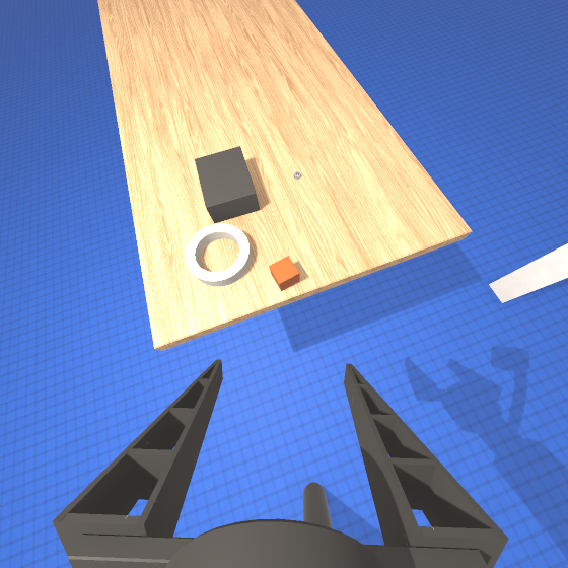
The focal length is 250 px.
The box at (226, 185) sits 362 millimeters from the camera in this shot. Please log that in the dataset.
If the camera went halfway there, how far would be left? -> Going by the figure you gave, it's 181 millimeters.
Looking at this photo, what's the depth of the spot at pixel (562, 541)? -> The depth is 763 millimeters.
